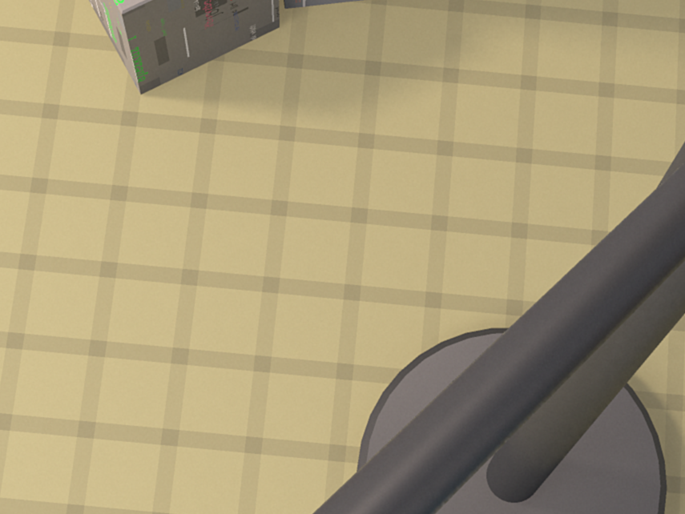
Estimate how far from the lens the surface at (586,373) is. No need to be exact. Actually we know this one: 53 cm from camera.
53 cm.
